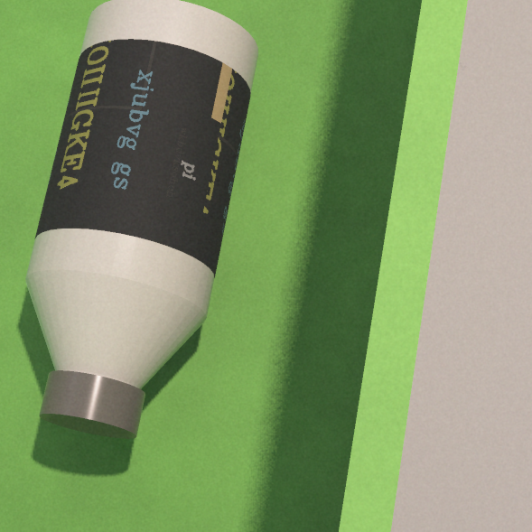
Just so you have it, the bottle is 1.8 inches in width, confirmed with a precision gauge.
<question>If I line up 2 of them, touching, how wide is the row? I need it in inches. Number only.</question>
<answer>3.6</answer>
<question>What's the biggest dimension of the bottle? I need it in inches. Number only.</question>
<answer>4.4</answer>
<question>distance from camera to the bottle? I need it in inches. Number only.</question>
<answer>12.4</answer>
